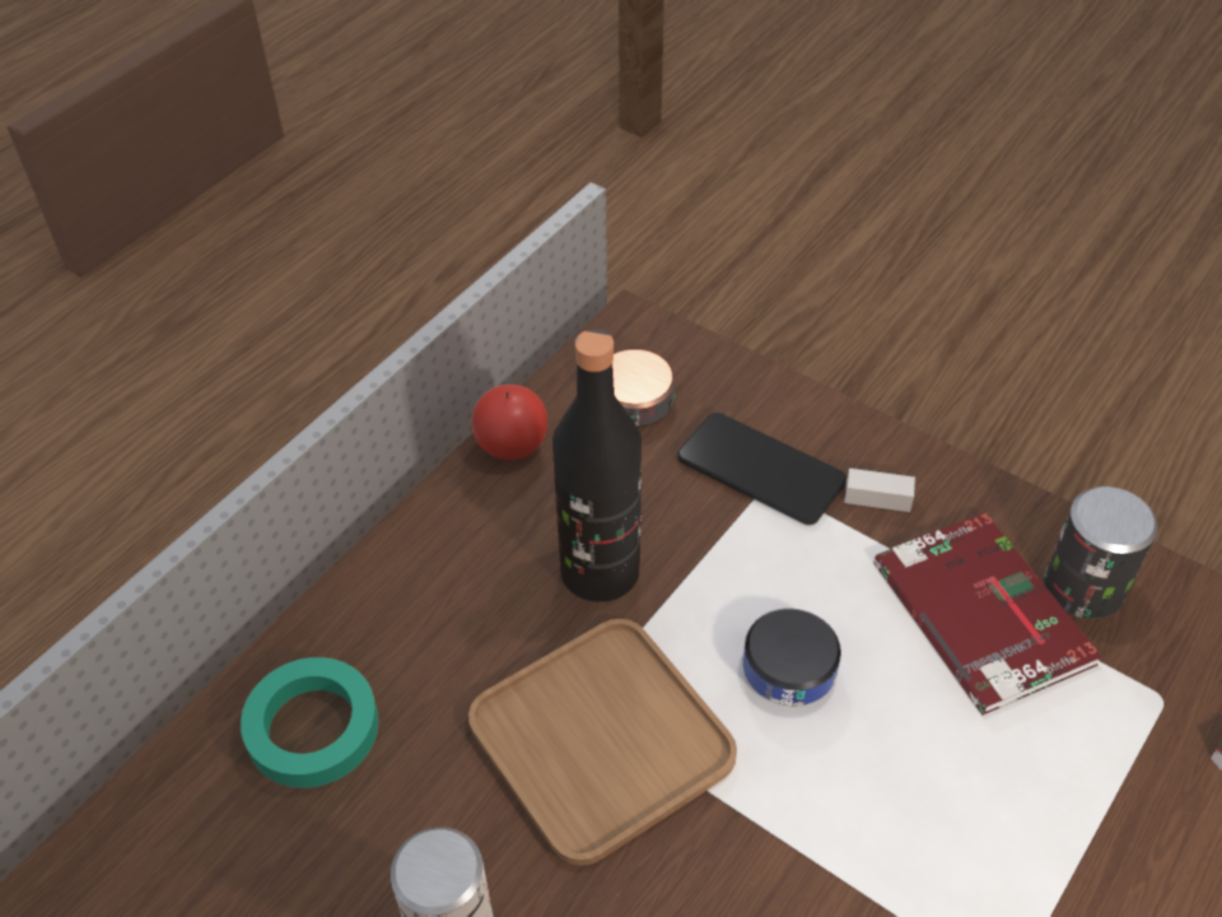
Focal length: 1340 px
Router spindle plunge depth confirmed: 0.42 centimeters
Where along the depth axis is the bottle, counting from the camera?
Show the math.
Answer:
True size ≈ 7.3 cm
Edges: (554, 466), (640, 466)
Size in pixels = 640 − 554 = 86 px
Depth = focal length × true size ÷ size in pixels = 1340 × 7.3 ÷ 86 = 113.7 cm
